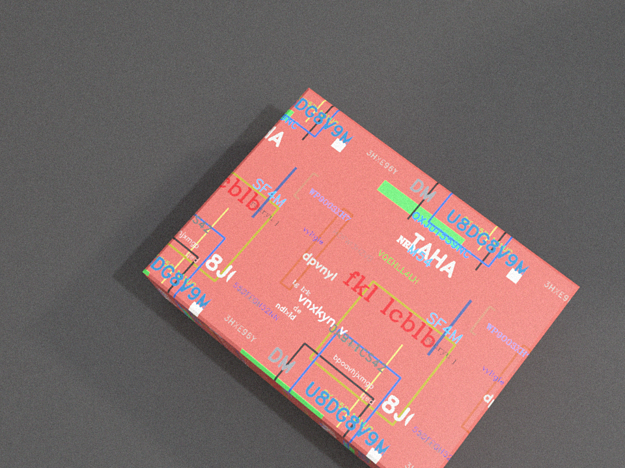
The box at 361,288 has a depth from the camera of 23cm.
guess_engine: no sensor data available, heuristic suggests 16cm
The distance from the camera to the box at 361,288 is 23cm.
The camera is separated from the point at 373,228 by 23cm.
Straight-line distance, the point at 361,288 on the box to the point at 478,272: 3cm.
